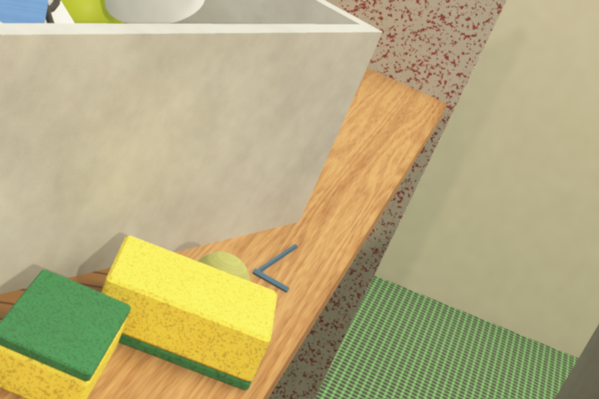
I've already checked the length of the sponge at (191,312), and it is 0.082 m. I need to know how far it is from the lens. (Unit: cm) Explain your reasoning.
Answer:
Real size ≈ 8.2 cm (your figure)
Edges: (105, 281), (268, 344)
Size in pixels = √((268 - 105)² + (344 - 281)²) = 175 px
Focal length ≈ 1190 px
Distance from the camera = focal length · real size / size in pixels = 1190 · 8.2 / 175 = 55.8 cm
